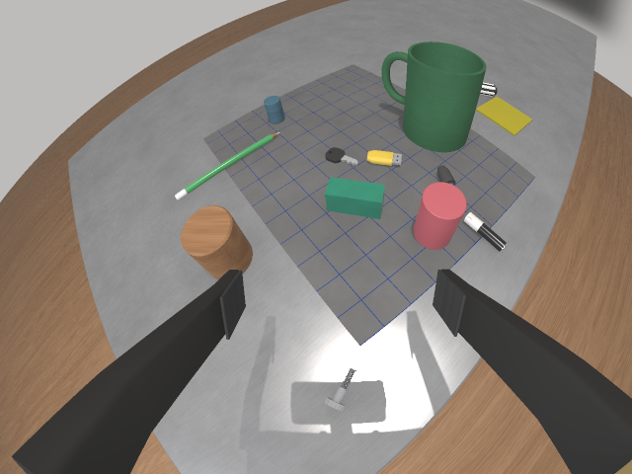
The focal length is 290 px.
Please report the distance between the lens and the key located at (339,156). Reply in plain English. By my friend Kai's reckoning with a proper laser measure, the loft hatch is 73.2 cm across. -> The depth is 29.4 cm.
